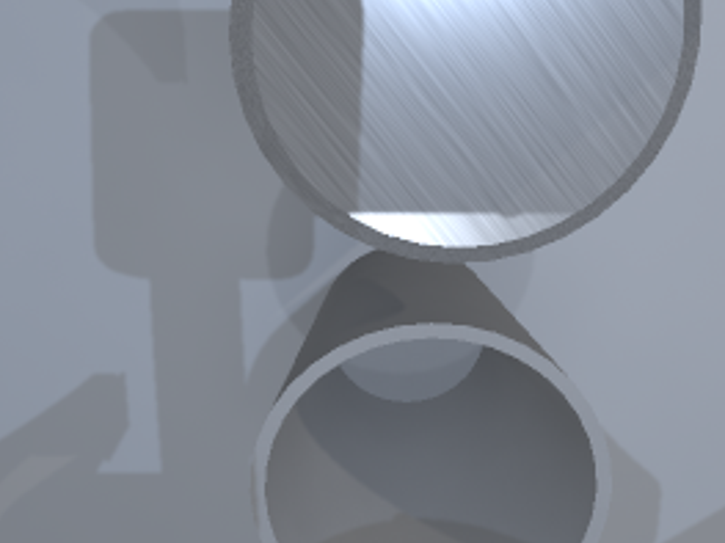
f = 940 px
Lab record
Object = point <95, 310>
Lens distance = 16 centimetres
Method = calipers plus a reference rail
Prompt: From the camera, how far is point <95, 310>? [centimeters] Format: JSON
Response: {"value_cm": 16}

